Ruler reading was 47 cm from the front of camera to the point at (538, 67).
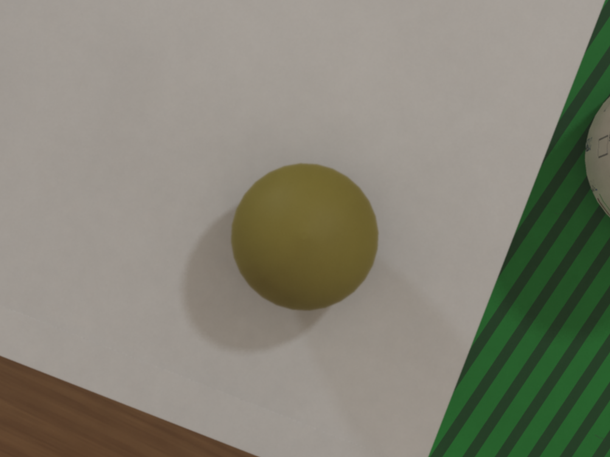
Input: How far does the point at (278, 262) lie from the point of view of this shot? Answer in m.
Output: 0.432
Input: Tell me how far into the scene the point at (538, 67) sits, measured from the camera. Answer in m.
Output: 0.47
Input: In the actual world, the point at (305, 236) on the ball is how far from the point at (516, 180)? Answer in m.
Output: 0.072
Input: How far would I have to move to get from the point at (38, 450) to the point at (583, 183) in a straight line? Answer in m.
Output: 0.255
